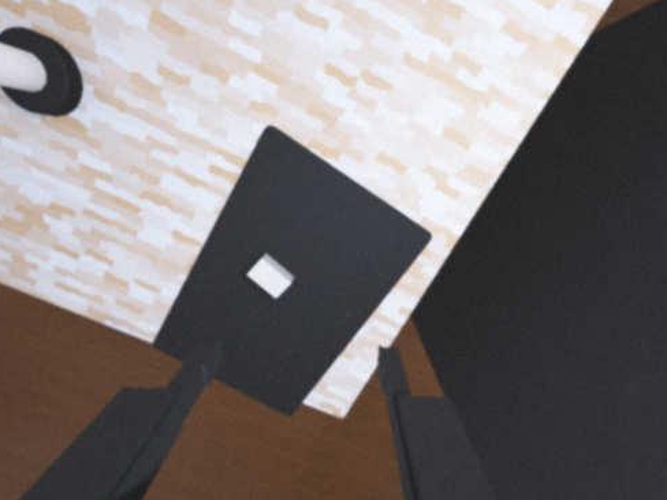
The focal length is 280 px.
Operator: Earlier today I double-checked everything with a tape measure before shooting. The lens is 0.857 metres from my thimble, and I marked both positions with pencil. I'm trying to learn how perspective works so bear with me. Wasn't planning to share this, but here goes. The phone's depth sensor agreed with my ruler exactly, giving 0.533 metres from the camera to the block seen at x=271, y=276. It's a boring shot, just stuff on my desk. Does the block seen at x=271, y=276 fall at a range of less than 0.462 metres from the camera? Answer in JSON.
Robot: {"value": false}
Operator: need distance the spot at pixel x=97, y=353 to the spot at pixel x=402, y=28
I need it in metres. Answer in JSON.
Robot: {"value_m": 2.837}
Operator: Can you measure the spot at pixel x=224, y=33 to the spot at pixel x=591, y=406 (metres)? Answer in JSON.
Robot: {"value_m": 0.957}
